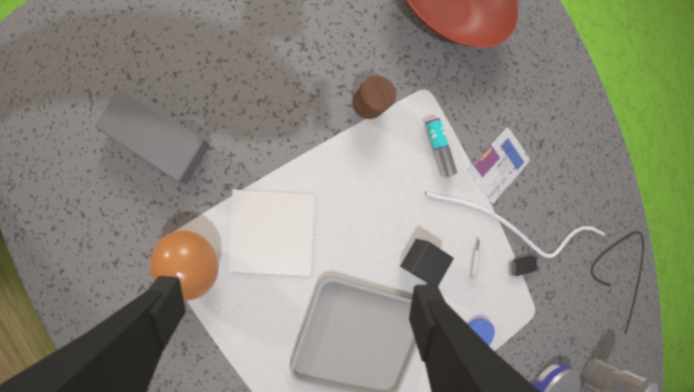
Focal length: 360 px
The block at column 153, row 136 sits 30.4 centimeters from the camera.
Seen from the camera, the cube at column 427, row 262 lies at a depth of 35.5 centimeters.
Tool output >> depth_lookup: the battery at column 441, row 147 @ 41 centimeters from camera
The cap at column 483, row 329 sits 42.5 centimeters from the camera.
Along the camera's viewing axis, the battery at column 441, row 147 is 41 centimeters out.
